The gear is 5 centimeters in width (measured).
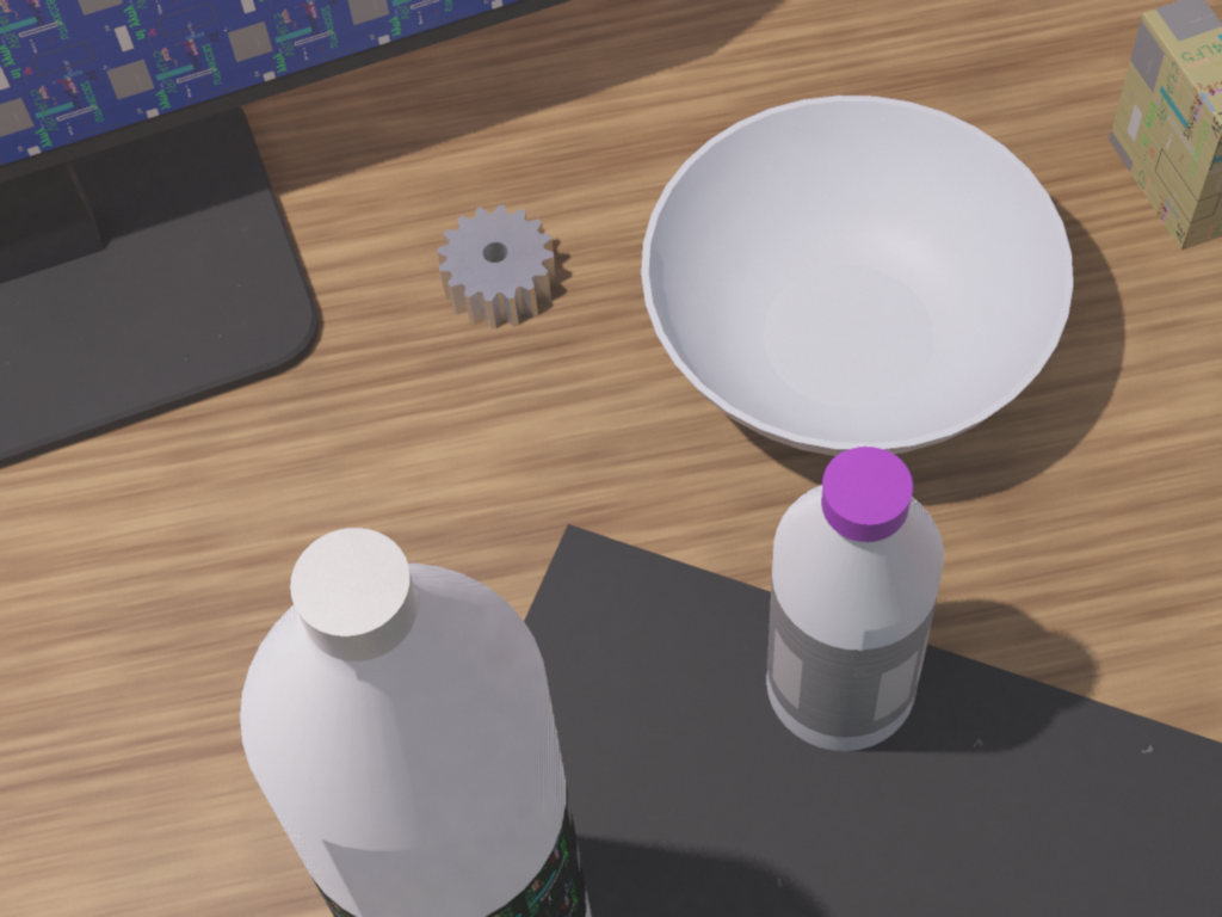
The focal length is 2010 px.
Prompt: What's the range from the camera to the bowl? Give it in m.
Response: 0.898 meters.

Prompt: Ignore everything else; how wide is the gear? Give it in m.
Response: 0.05 meters, as you mentioned.

